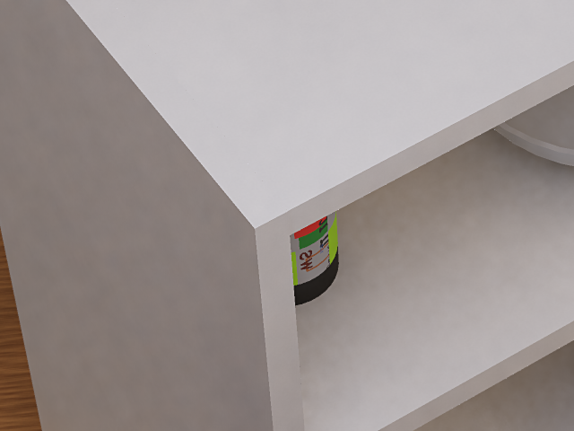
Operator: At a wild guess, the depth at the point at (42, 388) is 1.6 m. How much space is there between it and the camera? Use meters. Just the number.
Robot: 1.52
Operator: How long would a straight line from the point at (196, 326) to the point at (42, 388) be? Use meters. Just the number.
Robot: 0.344
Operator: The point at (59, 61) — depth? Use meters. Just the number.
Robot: 1.19
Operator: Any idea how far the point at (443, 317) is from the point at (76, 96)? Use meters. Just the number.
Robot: 0.195
